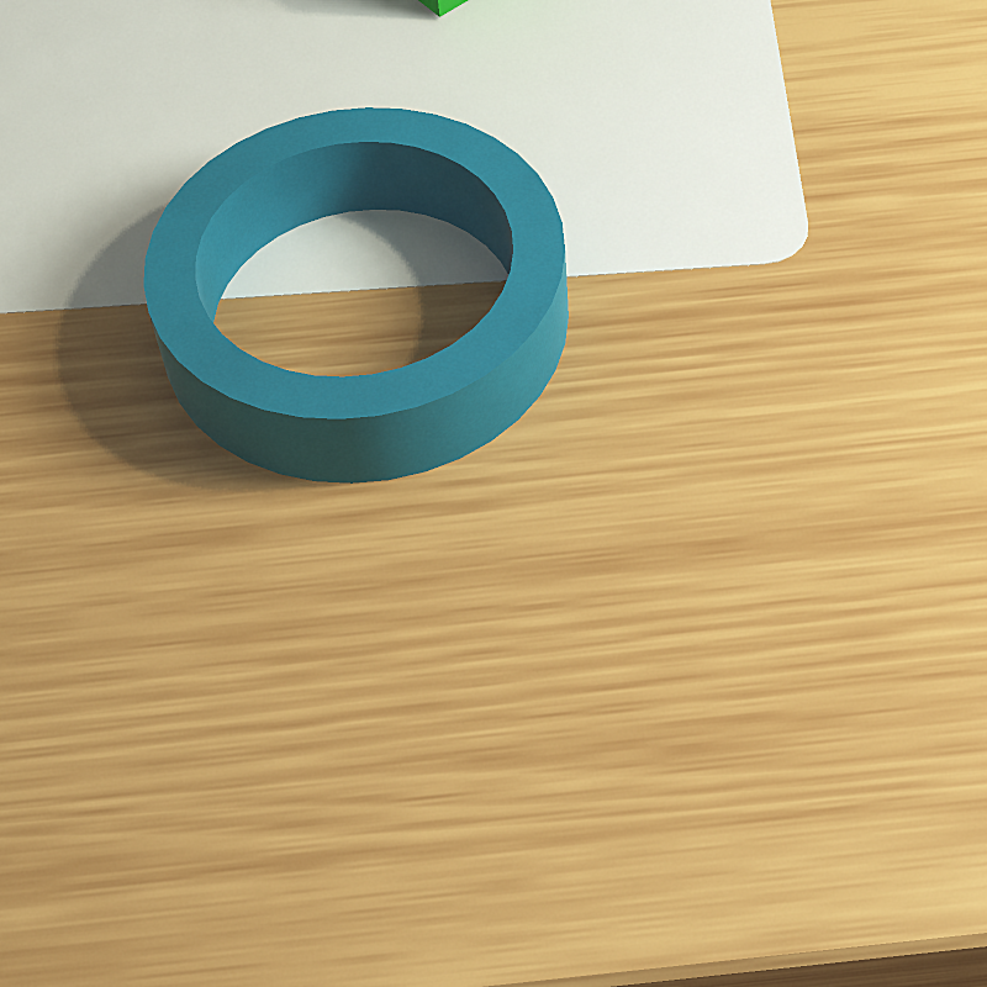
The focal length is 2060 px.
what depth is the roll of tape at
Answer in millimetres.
The roll of tape sits about 463 mm away.
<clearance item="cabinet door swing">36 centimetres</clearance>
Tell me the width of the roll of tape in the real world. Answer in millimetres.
It measures about 98 mm.
